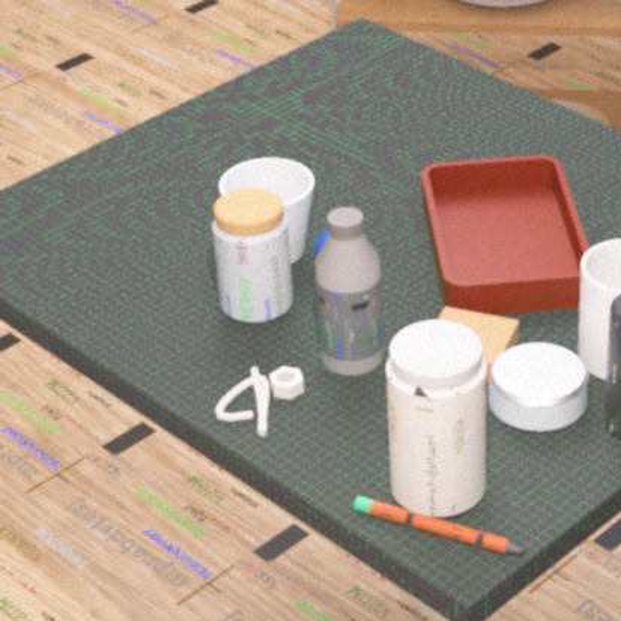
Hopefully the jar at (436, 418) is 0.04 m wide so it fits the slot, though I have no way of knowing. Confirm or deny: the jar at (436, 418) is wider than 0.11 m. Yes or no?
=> no
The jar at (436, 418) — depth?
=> 1.41 m from the camera.
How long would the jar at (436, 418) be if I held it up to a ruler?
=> It's 0.16 m long.
